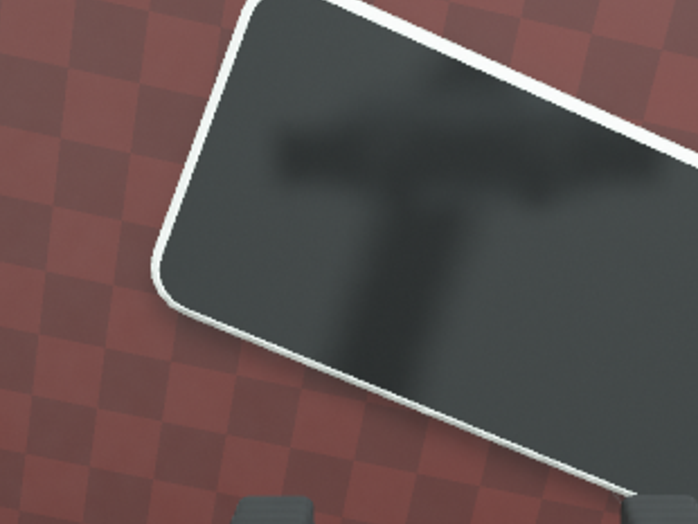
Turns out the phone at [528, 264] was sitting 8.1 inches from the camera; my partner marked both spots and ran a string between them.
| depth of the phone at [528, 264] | 8.1 inches |
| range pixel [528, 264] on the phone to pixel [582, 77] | 1.4 inches |
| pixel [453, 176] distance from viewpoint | 8 inches |
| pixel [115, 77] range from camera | 8.4 inches |
